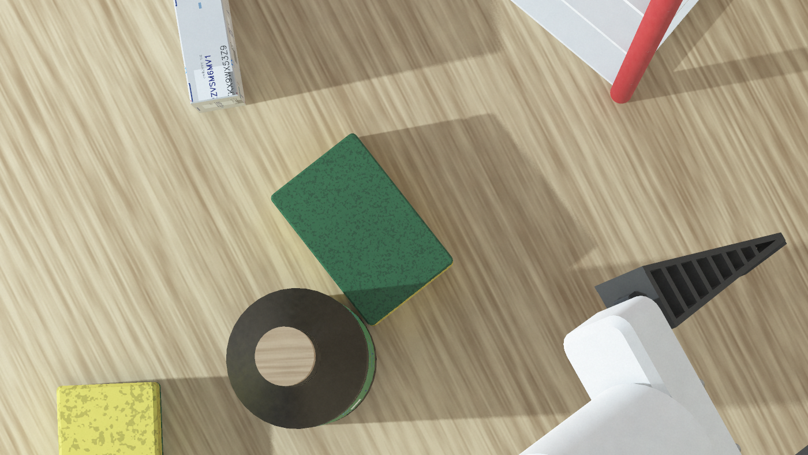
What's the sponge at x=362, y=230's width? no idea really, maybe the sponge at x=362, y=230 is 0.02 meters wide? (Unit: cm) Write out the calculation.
Depth ≈ 197.8 cm
Edge pixels: (320, 262), (404, 196)
Size in the image = √((404 - 320)² + (262 - 196)²) = 107 px
Focal length ≈ 3390 px
True size = depth × size in the image / focal length = 197.8 × 107 / 3390 = 6.2 cm
